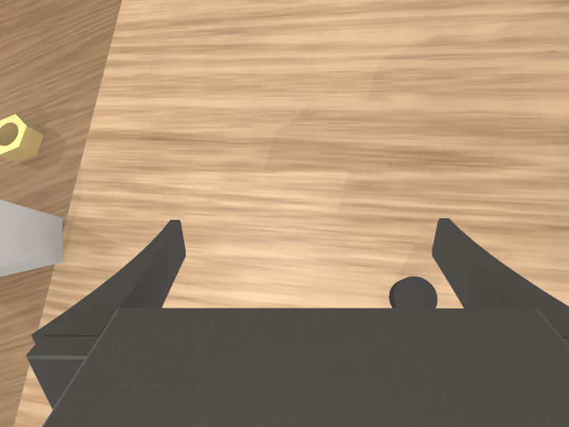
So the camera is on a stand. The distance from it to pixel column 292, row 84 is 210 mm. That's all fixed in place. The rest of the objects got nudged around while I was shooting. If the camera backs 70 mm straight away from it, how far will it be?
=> 280 mm
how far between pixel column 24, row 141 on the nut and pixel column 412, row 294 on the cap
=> approx. 250 mm
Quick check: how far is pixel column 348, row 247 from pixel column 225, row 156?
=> approx. 89 mm
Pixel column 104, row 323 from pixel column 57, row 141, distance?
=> approx. 205 mm
